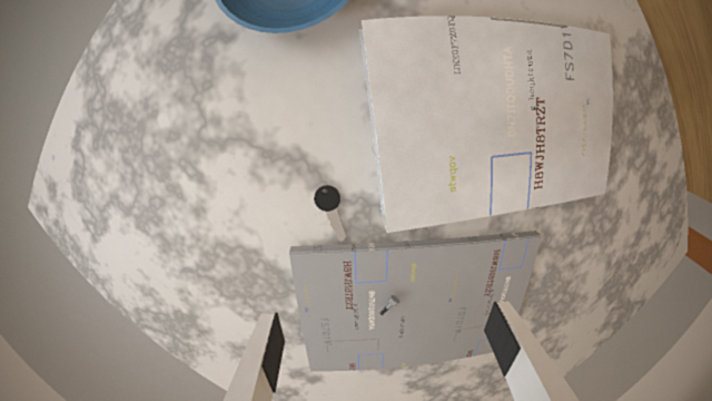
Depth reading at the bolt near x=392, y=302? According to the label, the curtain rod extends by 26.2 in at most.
9.2 in

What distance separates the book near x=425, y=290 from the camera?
9.5 in

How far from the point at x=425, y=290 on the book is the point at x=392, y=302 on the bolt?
1.2 in

